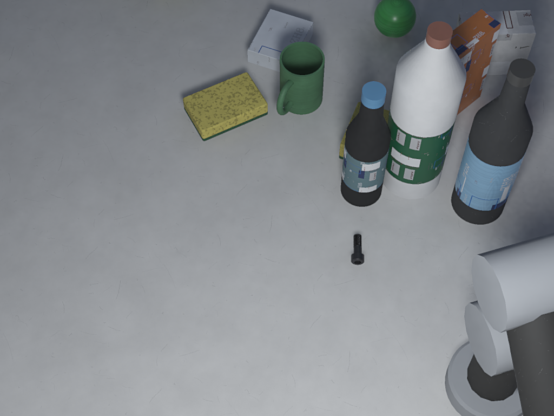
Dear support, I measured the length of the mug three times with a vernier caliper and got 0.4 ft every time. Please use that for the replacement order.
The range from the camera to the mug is 5.1 ft.
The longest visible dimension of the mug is 0.4 ft.
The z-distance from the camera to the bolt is 4.8 ft.
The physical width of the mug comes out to 0.2 ft.
